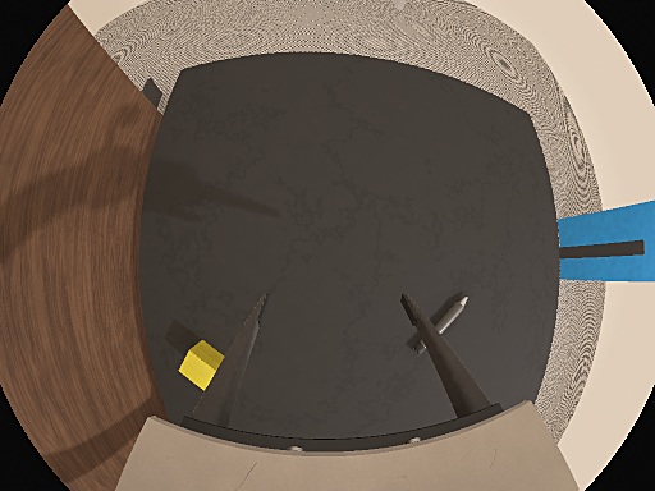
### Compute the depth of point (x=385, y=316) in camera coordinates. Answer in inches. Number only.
9.3

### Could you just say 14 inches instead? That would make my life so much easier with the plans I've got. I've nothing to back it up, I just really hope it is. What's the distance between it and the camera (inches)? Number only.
9.3

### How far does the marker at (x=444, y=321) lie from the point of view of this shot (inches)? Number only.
9.1

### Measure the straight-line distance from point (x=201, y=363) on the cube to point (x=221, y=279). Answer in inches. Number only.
3.8

